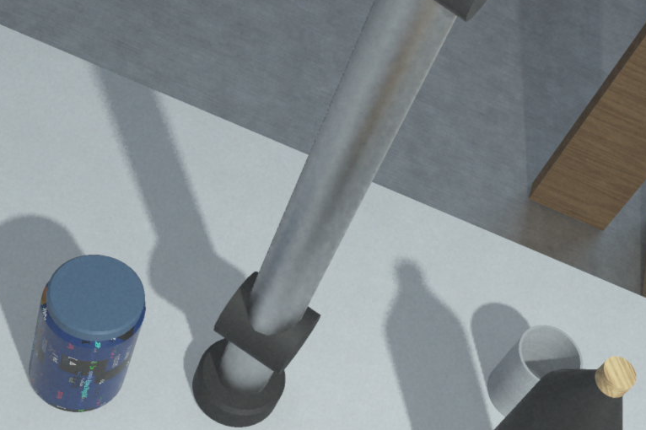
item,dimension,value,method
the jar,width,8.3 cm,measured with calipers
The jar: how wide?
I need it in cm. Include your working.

Physical size ≈ 8.3 cm, as given
Answer: 8.3 cm
